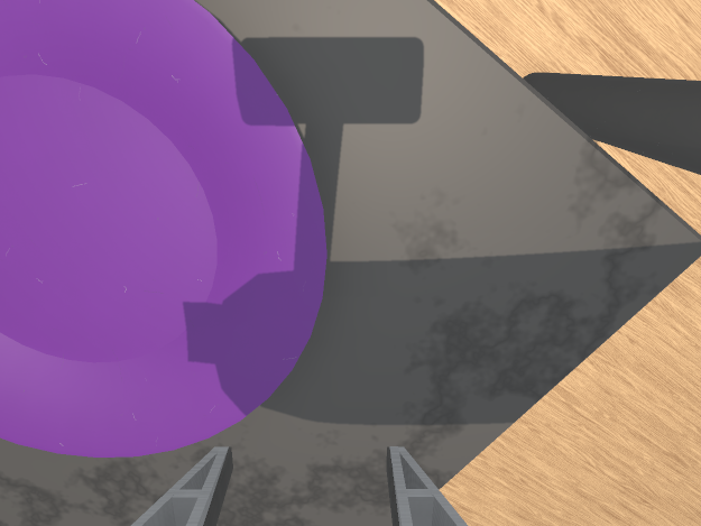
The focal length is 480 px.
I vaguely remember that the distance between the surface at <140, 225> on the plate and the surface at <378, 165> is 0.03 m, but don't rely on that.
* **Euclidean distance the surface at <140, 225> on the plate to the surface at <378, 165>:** 0.108 m.
